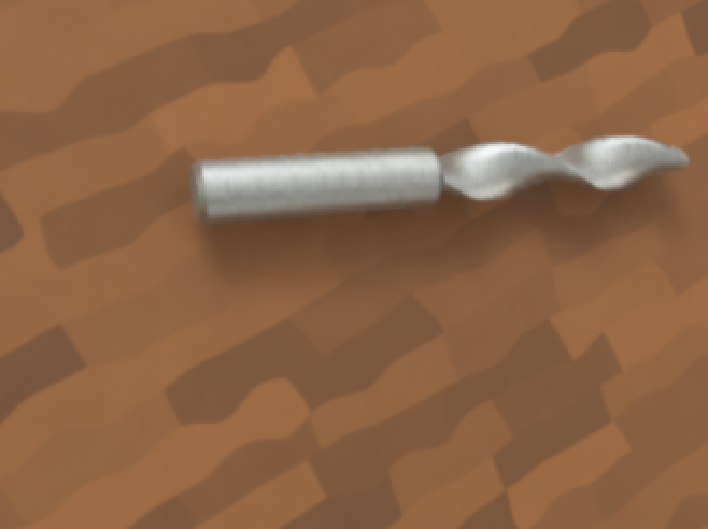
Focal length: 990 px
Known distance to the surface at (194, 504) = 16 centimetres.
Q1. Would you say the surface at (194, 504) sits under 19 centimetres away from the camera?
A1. Yep.

